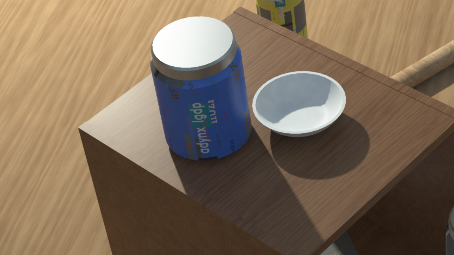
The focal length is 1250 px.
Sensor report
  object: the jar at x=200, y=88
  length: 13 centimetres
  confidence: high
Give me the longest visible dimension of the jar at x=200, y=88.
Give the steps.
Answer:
Actual size ≈ 13.0 cm (given)
Answer: 13.0 cm
